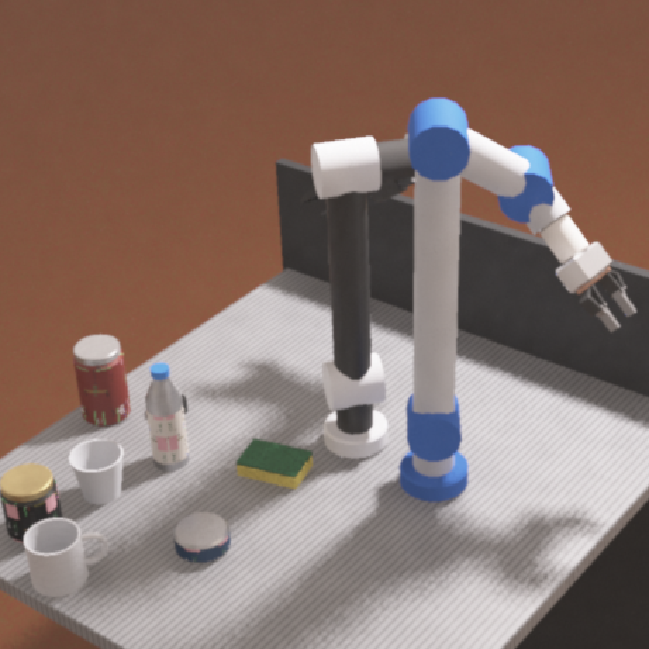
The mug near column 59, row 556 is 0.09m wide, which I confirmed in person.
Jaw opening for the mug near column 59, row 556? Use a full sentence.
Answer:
The true width of the mug near column 59, row 556 is 0.09m.
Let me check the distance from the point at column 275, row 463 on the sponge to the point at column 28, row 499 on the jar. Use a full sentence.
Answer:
As the crow flies, the point at column 275, row 463 on the sponge to the point at column 28, row 499 on the jar is 0.3m.
